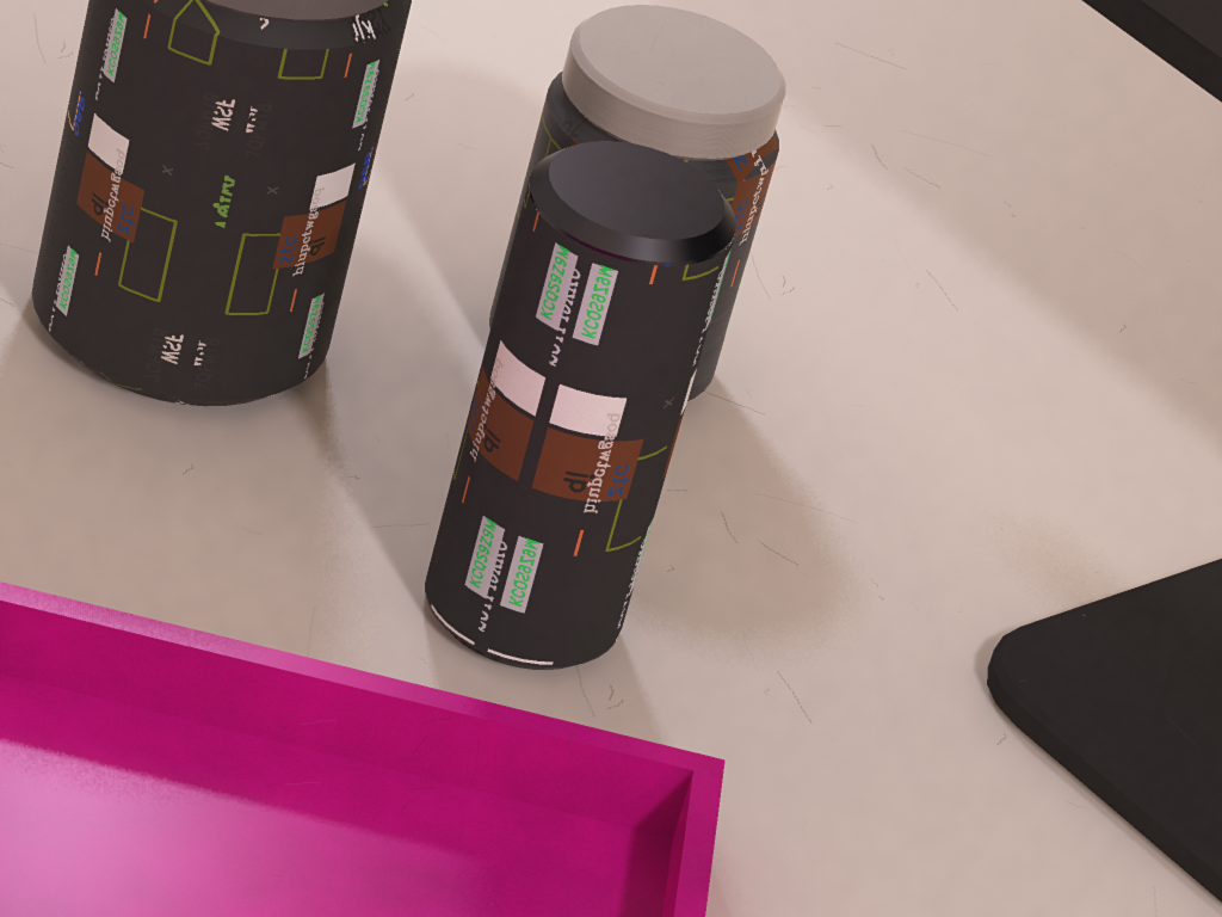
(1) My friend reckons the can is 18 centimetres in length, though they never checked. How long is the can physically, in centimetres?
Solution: 14 centimetres.
